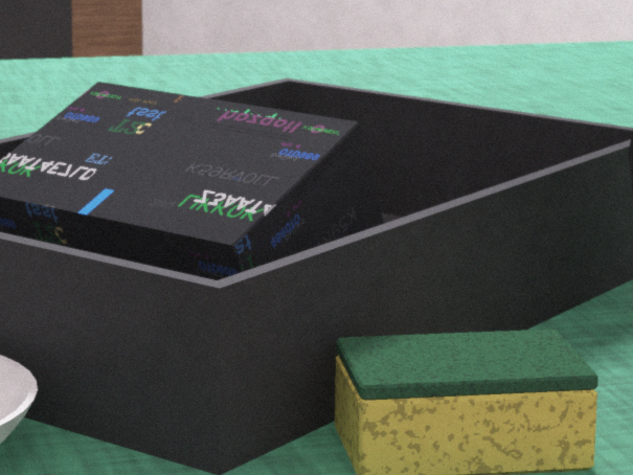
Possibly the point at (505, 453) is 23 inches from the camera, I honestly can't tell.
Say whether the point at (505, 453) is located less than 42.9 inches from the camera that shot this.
yes
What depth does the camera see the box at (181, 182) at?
33.6 inches
